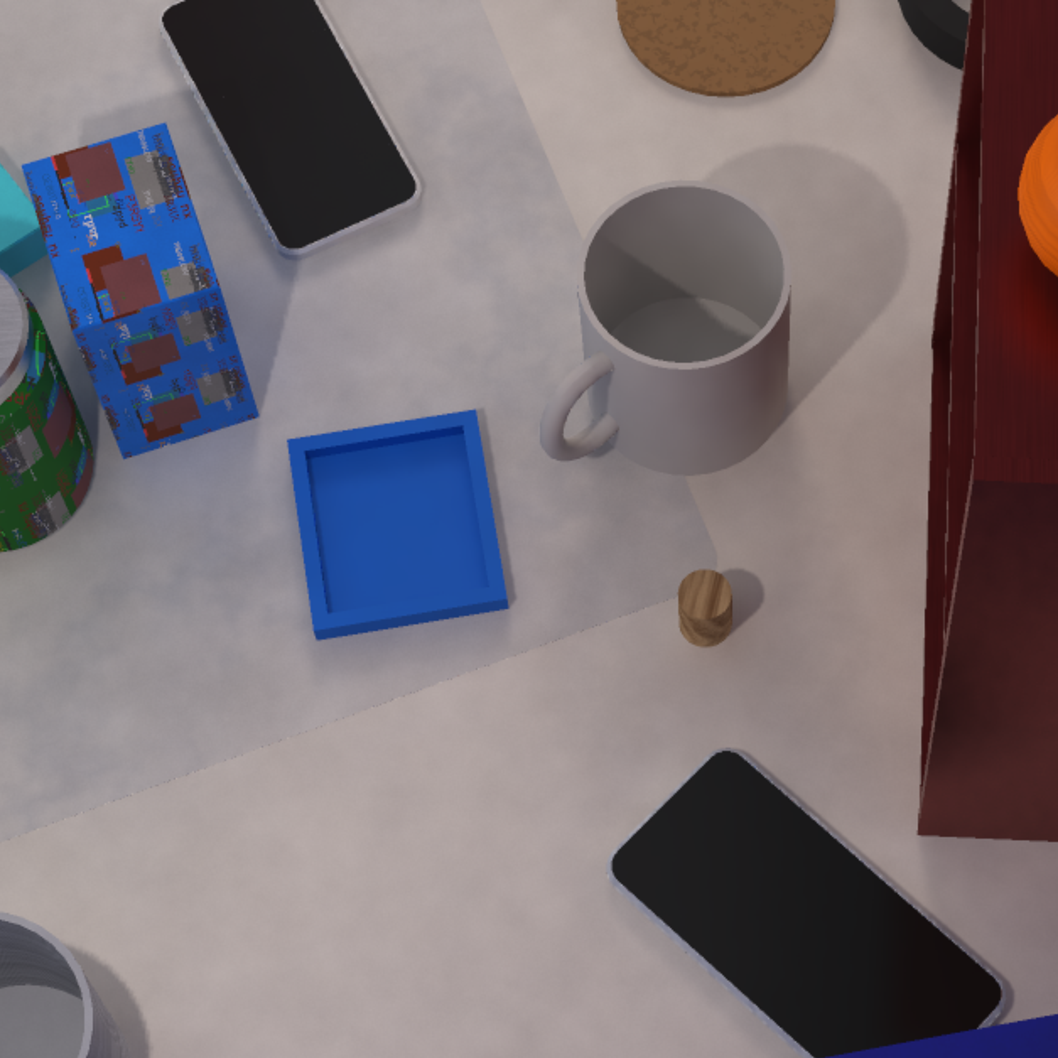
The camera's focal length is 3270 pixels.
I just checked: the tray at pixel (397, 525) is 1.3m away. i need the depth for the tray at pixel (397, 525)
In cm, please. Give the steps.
Distance from the camera = 130.0 cm (as stated)
Answer: 130.0 cm
